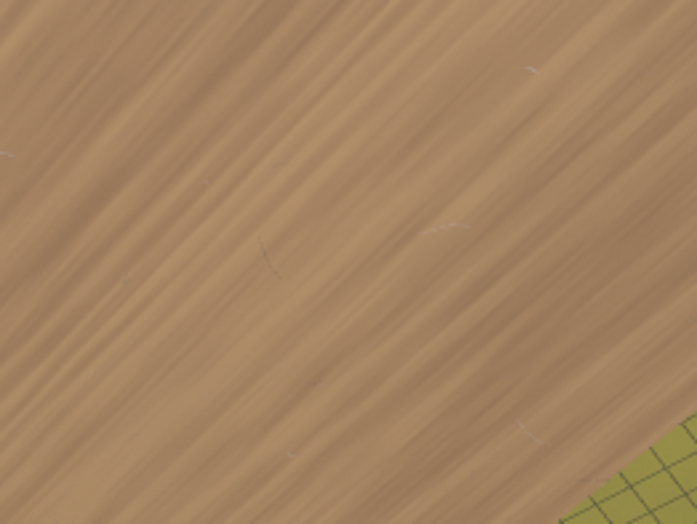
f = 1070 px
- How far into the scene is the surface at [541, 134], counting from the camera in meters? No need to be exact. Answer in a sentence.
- That's 0.19m.
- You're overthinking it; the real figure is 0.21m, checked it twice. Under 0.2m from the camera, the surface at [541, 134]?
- no
